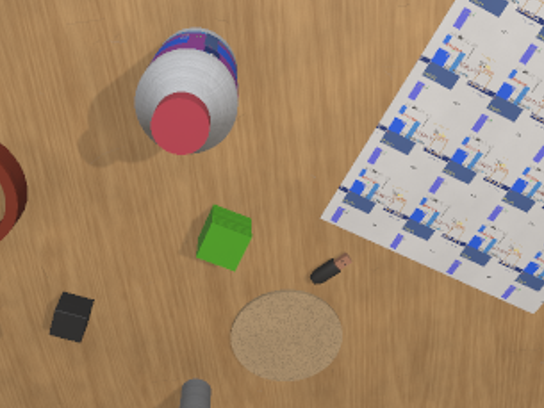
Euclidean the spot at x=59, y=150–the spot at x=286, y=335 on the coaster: 24.9 cm
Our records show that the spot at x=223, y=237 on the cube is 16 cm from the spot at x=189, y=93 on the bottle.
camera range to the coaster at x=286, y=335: 50.9 cm
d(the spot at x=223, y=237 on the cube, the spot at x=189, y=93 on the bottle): 16 cm
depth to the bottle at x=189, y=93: 29.5 cm
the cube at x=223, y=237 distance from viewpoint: 43.2 cm
